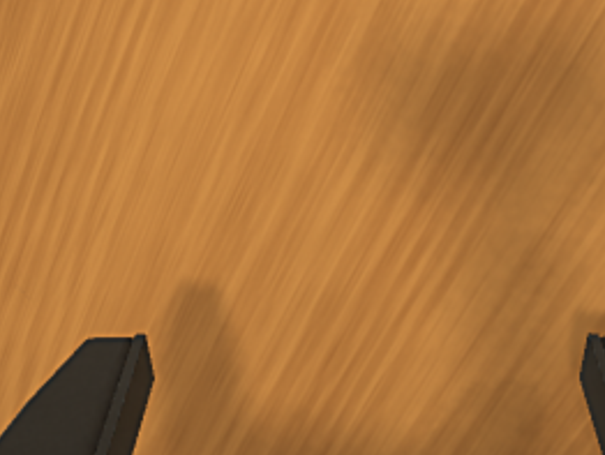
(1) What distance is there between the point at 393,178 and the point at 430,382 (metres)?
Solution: Roughly 0.038 metres.
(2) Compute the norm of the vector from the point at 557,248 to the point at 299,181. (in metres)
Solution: Roughly 0.046 metres.
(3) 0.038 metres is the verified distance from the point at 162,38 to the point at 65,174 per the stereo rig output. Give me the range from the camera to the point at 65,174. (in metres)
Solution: Roughly 0.164 metres.
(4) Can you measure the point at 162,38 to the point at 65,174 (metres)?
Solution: 0.038 metres.
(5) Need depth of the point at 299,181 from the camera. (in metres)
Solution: Roughly 0.144 metres.
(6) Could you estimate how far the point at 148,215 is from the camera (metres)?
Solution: Roughly 0.159 metres.
